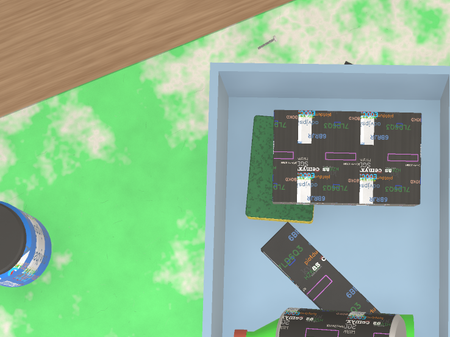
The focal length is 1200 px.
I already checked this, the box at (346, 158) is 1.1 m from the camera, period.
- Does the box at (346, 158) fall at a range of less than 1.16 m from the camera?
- yep
